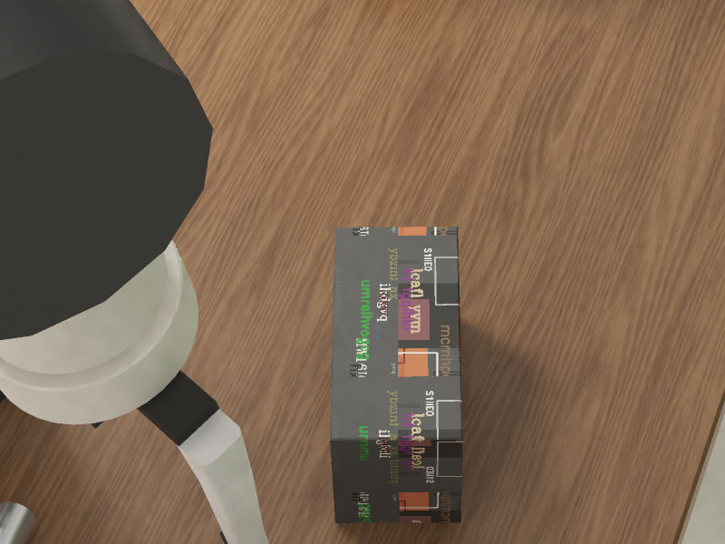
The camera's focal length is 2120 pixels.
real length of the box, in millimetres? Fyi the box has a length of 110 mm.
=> 110
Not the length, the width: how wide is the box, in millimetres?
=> 46
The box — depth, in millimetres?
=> 755
